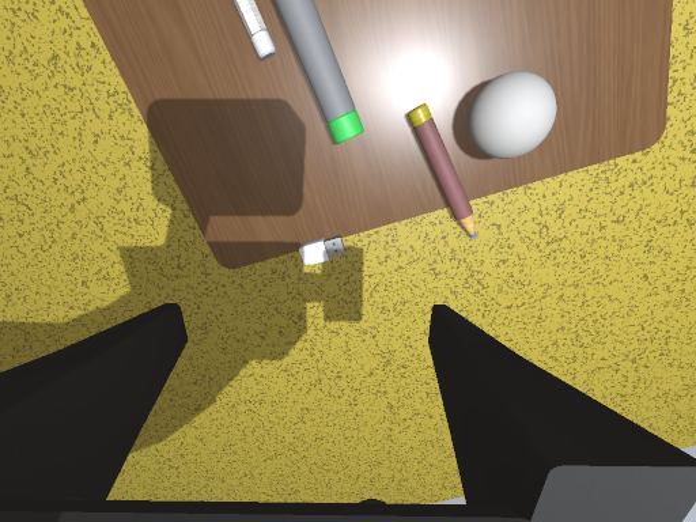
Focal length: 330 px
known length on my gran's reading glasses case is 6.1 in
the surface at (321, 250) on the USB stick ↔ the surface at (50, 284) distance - 8.4 in
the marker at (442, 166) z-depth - 7.8 in
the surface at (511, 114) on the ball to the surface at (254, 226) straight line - 6.5 in
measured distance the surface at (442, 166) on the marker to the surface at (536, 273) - 4.3 in
